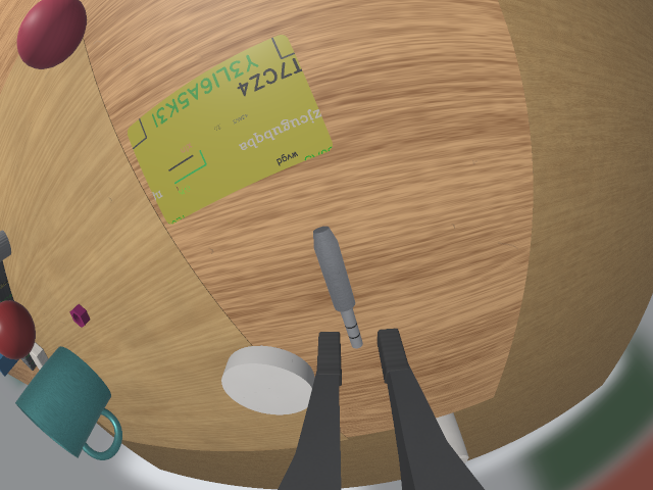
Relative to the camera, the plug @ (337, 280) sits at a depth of 111 mm.
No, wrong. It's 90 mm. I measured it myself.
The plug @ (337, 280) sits 90 mm from the camera.
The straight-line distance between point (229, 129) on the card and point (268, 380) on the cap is 107 mm.
